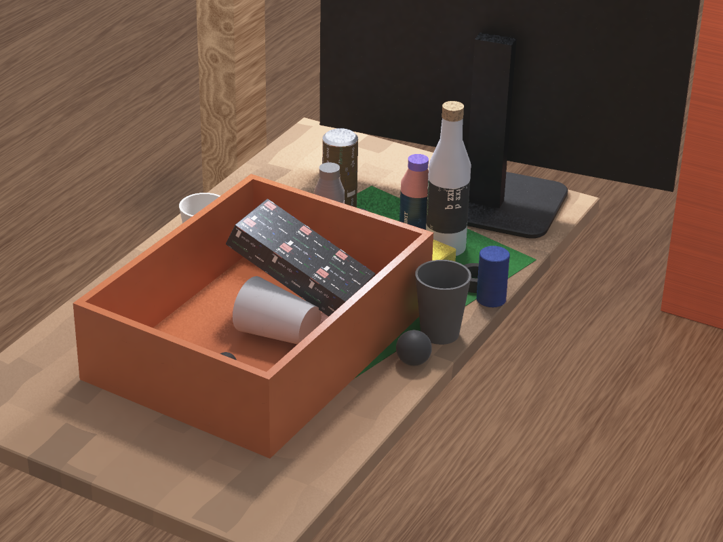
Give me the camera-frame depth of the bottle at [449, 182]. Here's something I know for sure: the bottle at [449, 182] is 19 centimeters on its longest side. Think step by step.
Actual span = 19.0 cm (given)
Edge pixels: (445, 244), (453, 101)
Span in the image = √((453 − 445)² + (244 − 101)²) = 143 px
Focal length ≈ 1660 px
Distance = focal length × actual span ÷ span in the image = 1660 × 19.0 ÷ 143 = 220.6 cm
